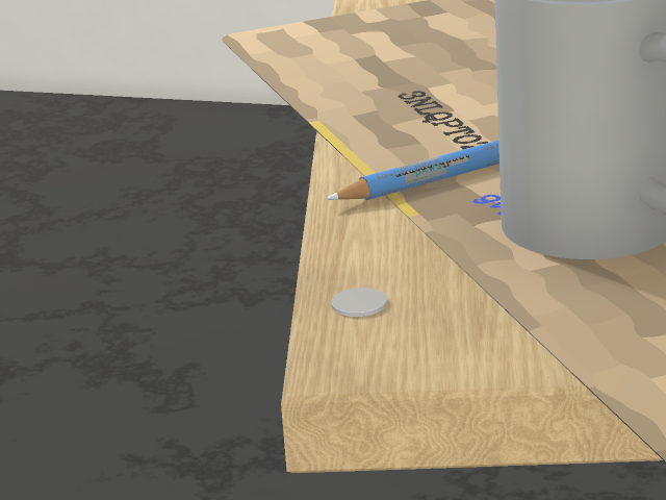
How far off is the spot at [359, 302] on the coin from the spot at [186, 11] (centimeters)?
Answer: They're about 295.9 cm apart.
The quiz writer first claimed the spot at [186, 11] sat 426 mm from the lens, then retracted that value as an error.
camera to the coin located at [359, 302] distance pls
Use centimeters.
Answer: Somewhere near 68.1 cm.
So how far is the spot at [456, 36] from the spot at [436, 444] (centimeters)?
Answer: The distance is about 36.6 cm.
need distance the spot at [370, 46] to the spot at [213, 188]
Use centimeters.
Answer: About 231.7 cm apart.
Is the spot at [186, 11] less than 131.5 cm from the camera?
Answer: no
